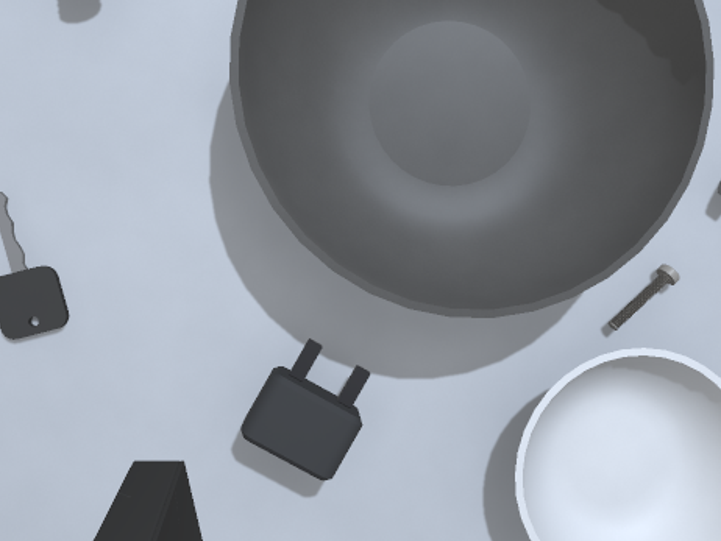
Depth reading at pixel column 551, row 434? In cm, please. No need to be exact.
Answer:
26 cm
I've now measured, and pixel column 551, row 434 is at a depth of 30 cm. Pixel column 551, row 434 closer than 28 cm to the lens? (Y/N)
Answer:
N
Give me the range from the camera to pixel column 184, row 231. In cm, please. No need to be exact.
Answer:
29 cm
